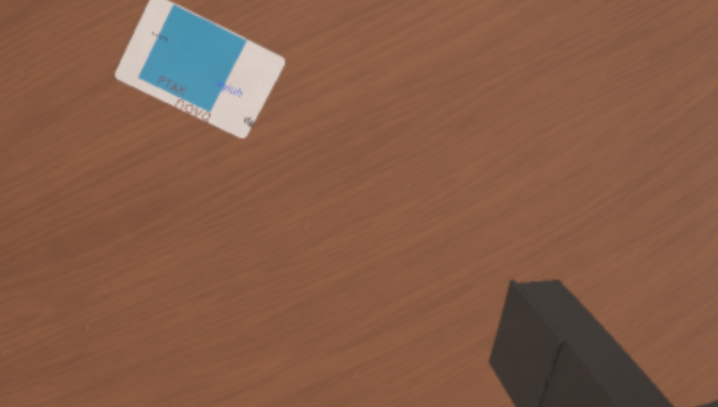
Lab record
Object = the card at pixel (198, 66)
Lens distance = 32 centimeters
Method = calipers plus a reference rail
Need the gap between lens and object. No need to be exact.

32 centimeters

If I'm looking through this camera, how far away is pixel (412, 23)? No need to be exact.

35 centimeters

